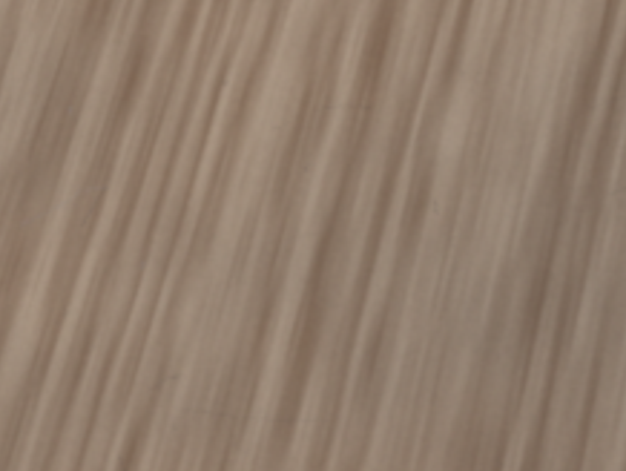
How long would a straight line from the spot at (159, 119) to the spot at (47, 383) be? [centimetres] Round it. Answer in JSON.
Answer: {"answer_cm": 5}
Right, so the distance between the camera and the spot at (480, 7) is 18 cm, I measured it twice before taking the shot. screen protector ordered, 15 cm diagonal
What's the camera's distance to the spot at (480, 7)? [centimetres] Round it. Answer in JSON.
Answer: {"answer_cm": 18}
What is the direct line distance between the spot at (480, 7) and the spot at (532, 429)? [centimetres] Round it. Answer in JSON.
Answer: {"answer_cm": 8}
